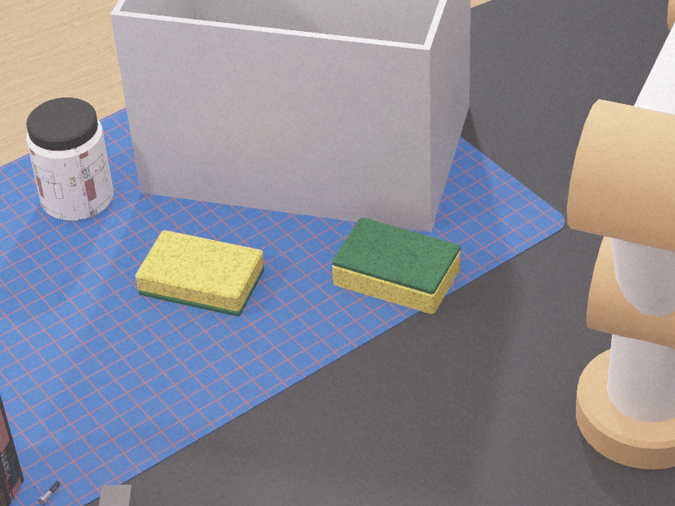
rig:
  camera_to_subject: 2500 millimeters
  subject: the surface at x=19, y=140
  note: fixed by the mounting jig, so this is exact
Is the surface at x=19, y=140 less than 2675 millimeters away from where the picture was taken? Yep.
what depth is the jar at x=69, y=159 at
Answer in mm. 1404 millimeters.
